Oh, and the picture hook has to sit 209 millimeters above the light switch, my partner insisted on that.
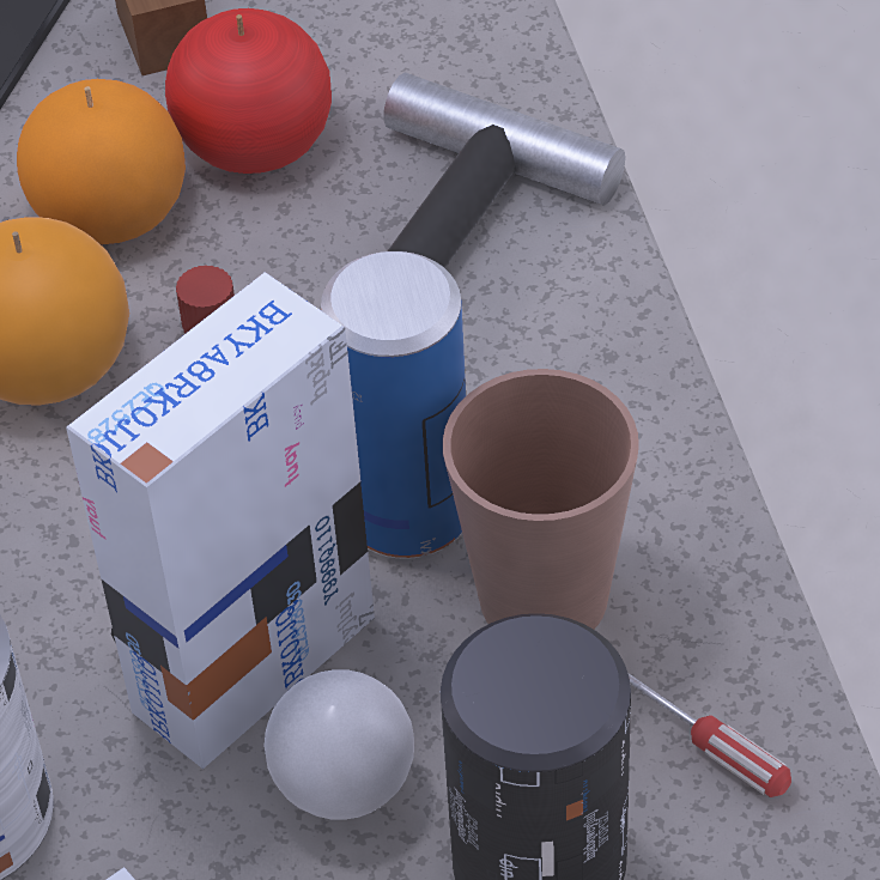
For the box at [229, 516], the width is 107 millimeters.
